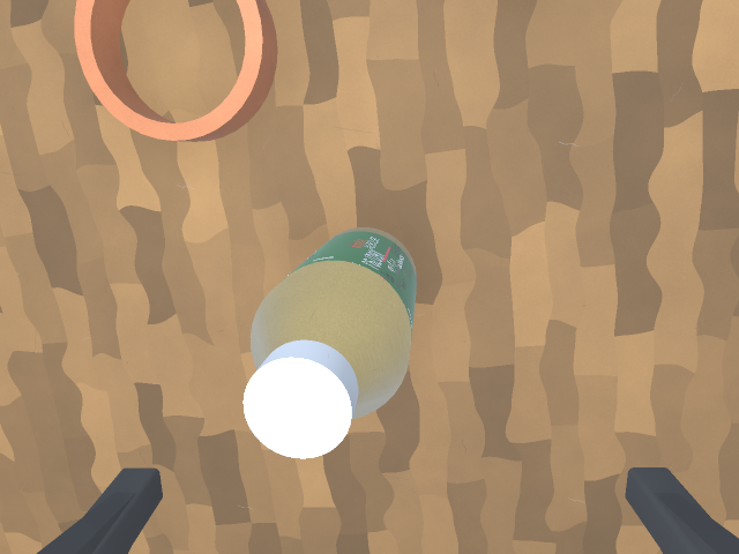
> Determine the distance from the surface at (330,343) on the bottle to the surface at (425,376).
about 0.15 m
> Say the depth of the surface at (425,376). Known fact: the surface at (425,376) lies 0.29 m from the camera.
0.29 m
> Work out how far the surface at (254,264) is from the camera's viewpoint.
about 0.286 m
